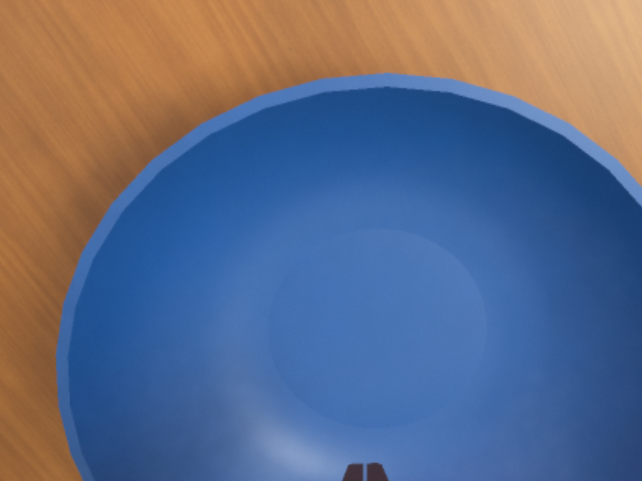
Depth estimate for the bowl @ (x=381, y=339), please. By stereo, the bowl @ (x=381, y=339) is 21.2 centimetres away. 21.2 centimetres
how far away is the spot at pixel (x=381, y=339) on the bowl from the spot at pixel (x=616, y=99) about 10.3 centimetres
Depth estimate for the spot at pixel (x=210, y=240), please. about 19.2 centimetres
